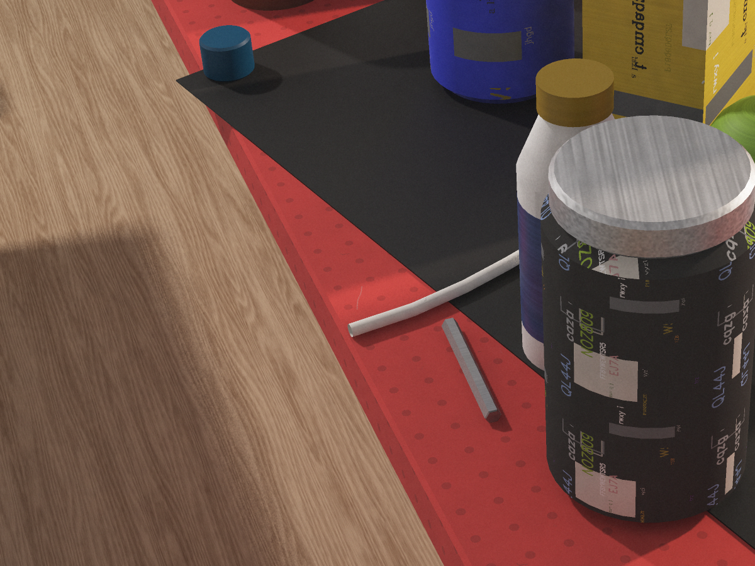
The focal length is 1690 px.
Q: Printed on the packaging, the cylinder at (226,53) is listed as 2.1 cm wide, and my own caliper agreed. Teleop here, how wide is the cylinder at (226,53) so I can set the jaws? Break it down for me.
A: True span ≈ 2.1 cm (given)
No estimate is needed, so the answer is 2.1 cm.
